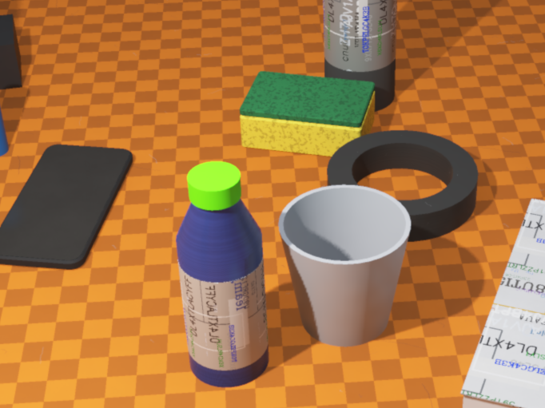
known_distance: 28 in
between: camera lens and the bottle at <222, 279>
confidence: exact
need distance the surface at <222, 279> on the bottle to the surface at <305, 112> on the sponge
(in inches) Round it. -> About 11 in.
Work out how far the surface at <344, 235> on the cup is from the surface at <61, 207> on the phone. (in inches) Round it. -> About 9 in.
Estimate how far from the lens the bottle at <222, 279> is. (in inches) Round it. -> 28 in.
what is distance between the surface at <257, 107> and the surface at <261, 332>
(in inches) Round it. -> About 10 in.
